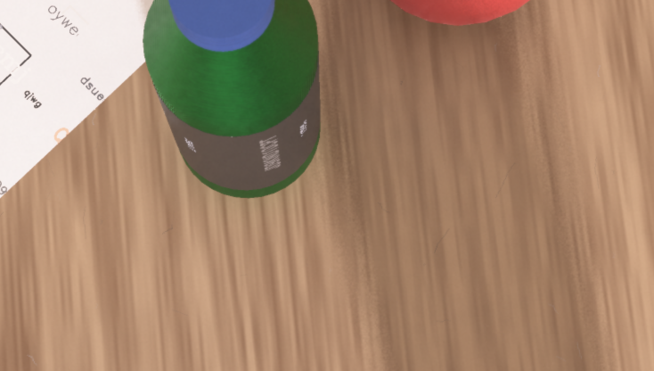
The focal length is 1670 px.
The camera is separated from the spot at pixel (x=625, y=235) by 62 cm.
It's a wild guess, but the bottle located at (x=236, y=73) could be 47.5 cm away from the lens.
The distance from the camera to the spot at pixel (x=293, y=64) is 50.6 cm.
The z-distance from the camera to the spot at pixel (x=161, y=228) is 62.1 cm.
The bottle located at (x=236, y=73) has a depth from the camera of 49.3 cm.
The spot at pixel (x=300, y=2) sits 51.2 cm from the camera.
